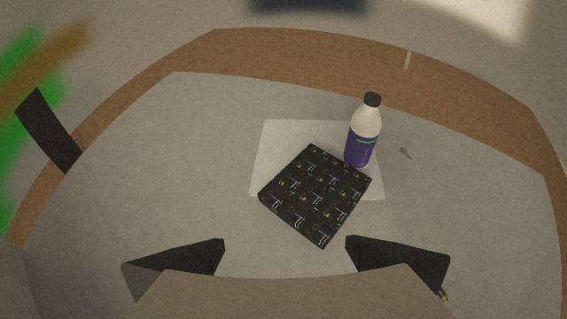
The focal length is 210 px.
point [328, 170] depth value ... 40 centimeters
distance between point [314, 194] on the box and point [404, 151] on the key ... 27.5 centimeters
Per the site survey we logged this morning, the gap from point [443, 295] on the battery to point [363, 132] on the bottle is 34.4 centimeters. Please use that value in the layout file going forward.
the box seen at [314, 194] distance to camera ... 36.8 centimeters
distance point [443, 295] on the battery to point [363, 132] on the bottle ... 34.4 centimeters
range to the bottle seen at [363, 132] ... 34.5 centimeters
